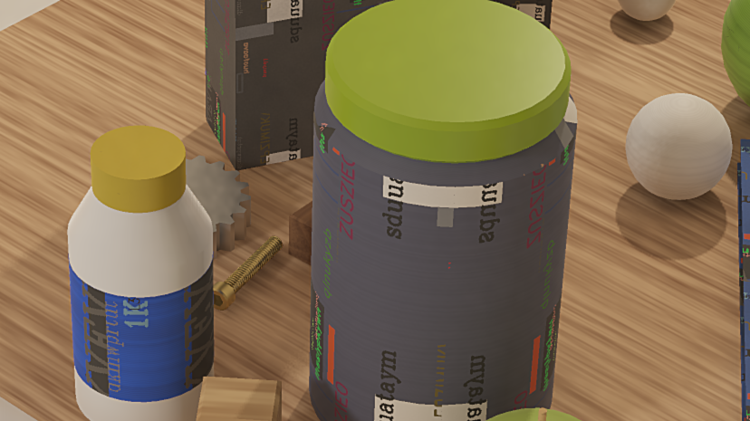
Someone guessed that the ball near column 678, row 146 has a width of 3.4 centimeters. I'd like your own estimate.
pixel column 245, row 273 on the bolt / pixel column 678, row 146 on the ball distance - 16.7 centimeters
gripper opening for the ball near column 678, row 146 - 3.9 centimeters
